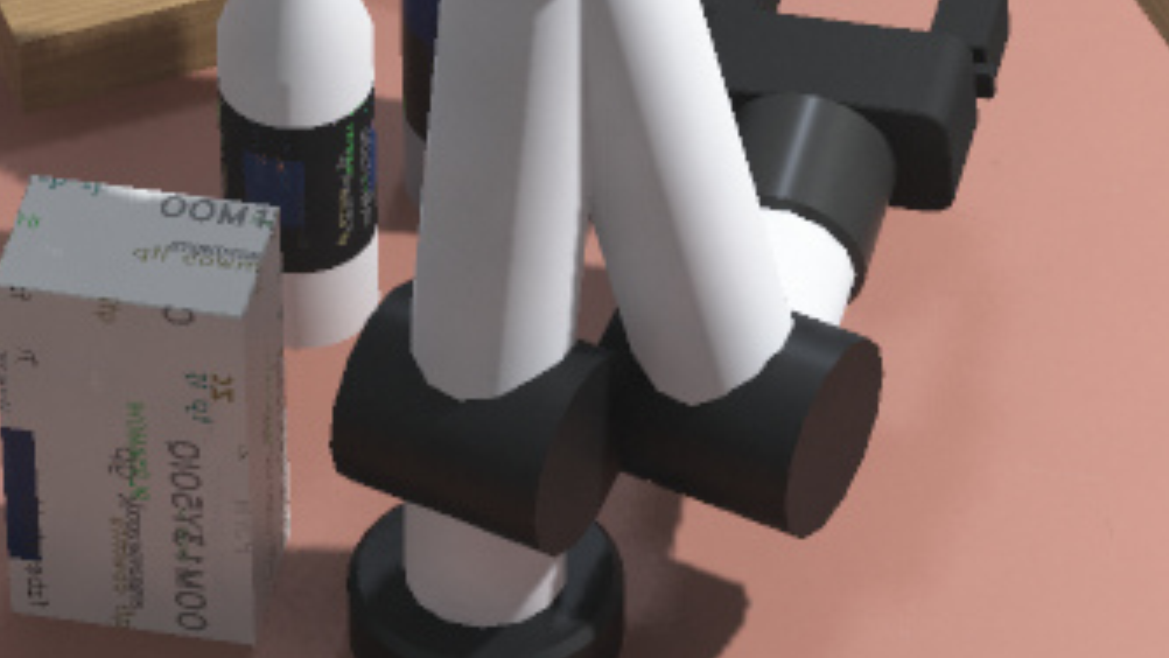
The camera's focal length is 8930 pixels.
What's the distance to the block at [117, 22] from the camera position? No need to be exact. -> 3.6 m
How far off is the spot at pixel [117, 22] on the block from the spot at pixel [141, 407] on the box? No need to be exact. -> 0.3 m
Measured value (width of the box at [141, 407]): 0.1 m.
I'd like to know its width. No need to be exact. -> 0.1 m
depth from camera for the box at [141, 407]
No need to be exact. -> 3.1 m
